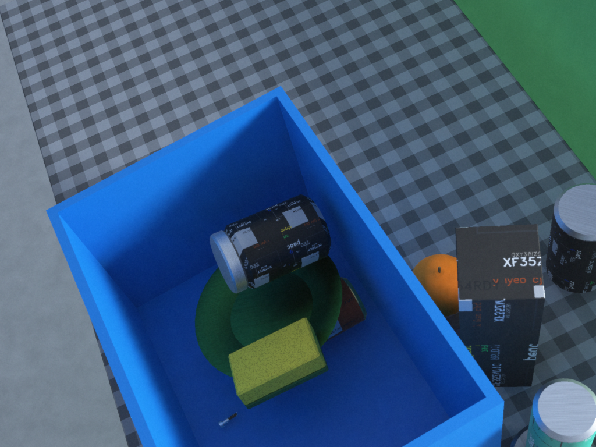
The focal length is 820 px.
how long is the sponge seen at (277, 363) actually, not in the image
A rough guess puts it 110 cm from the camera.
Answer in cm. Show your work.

Distance ≈ 78.3 cm
Edge pixels: (234, 383), (319, 342)
Span in pixels = sqrt((319 - 234)^2 + (383 - 342)^2) = 94 px
Actual span = distance * span in pixels / focal length = 78.3 * 94 / 820 = 9.0 cm
